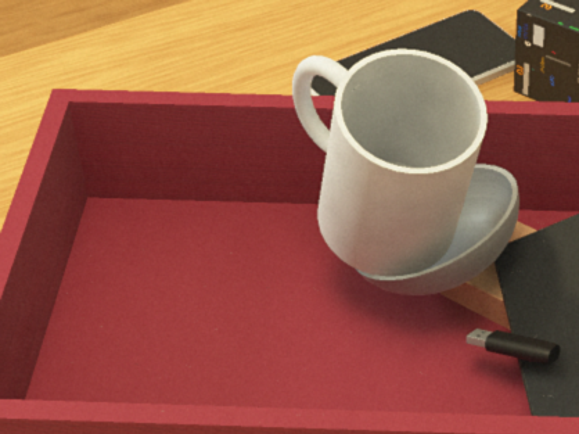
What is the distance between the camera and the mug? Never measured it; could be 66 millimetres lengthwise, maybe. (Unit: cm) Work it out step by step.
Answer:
Actual size ≈ 12.1 cm
Edge pixels: (385, 52), (402, 274)
Apparent size = √((402 - 385)² + (274 - 52)²) = 223 px
Focal length ≈ 1610 px
Distance from the camera = focal length × actual size / apparent size = 1610 × 12.1 / 223 = 87.4 cm
